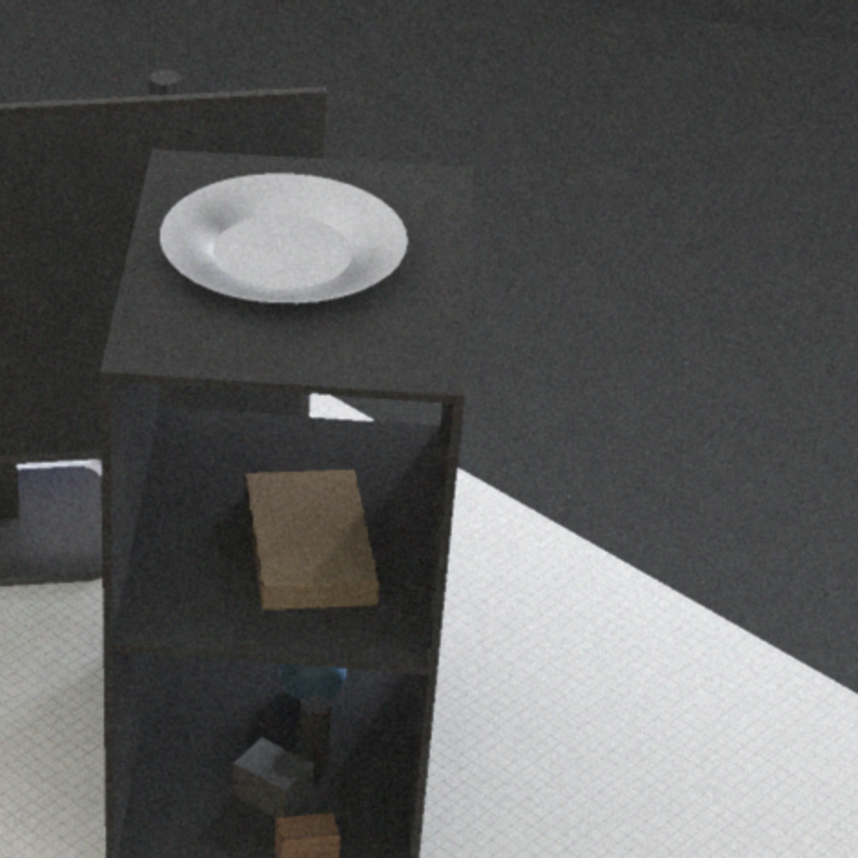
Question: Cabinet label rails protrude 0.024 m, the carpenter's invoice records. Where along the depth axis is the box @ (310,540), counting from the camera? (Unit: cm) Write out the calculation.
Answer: Physical size ≈ 8.8 cm
Endpoints: (254, 548), (366, 530)
Apparent size = √((366 - 254)² + (548 - 530)²) = 113 px
Focal length ≈ 2540 px
Distance from the camera = focal length × physical size / apparent size = 2540 × 8.8 / 113 = 197.8 cm
